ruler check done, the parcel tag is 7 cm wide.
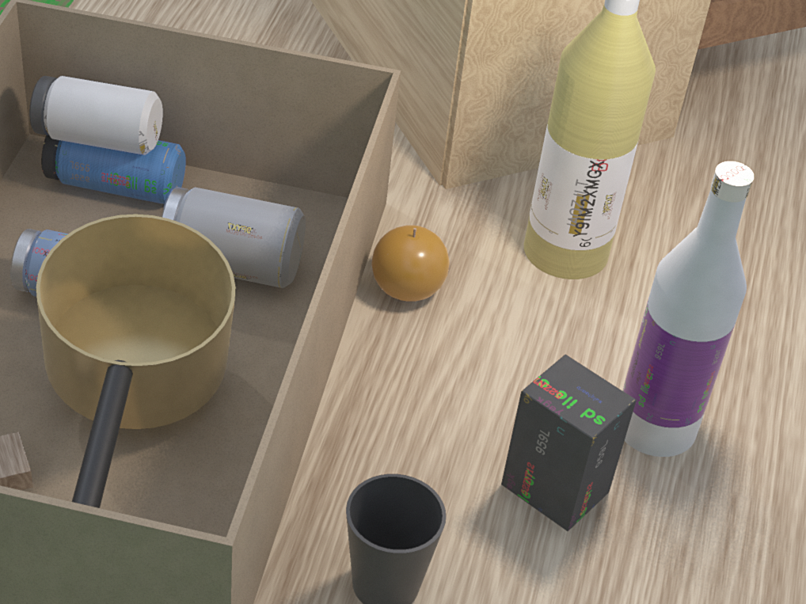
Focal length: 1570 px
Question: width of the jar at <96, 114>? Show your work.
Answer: Depth ≈ 155.0 cm
Endpoints: (90, 144), (101, 82)
Apparent size = √((101 - 90)² + (144 - 82)²) = 63 px
Real size = depth · apparent size / focal length = 155.0 · 63 / 1570 = 6.2 cm
